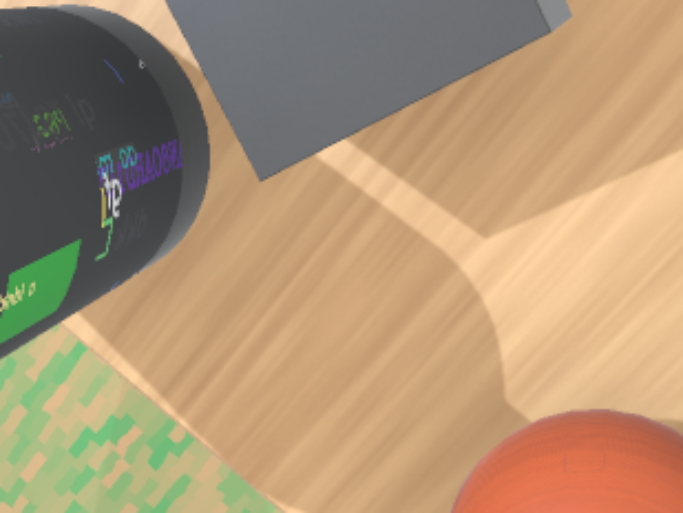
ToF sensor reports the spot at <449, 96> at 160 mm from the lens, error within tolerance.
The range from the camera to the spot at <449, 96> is 160 mm.
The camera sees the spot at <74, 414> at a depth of 1002 mm.
